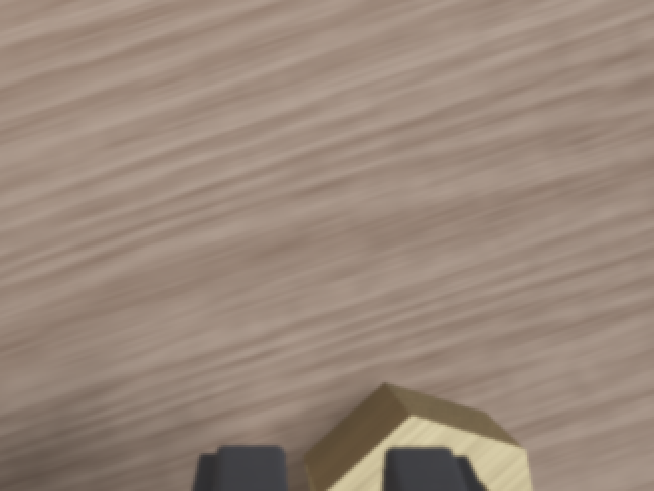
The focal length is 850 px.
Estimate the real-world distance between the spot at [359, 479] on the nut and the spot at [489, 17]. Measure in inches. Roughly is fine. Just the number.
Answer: 4
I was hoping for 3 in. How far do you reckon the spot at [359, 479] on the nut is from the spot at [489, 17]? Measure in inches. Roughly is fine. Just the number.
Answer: 4
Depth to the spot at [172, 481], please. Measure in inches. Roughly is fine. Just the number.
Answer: 7
